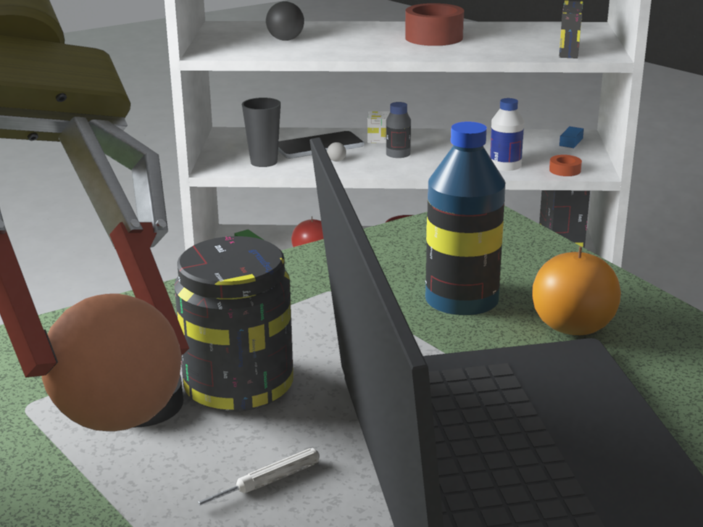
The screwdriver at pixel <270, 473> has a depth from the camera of 30.1 inches.
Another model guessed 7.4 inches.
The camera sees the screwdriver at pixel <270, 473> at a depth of 30.1 inches.
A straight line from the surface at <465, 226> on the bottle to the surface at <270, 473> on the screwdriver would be 11.6 inches long.
